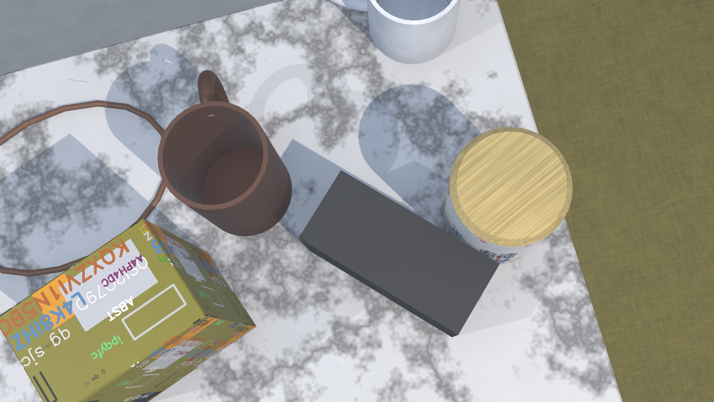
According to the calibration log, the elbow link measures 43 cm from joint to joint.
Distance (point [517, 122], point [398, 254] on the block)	15 cm
